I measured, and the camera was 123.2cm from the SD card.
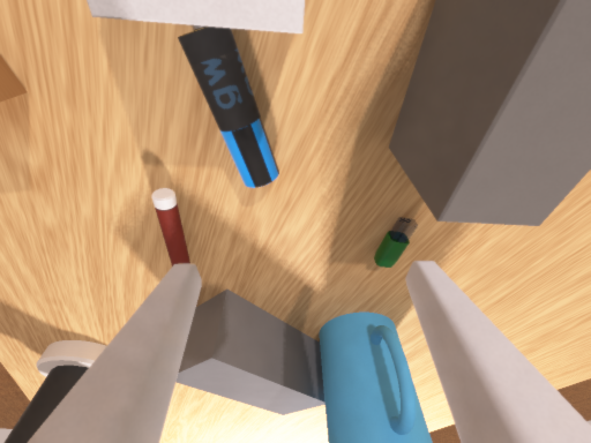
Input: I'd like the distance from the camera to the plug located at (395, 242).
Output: 18cm
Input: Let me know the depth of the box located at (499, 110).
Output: 7.2cm
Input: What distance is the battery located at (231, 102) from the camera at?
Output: 11.1cm
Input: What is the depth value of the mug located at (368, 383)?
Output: 21.2cm
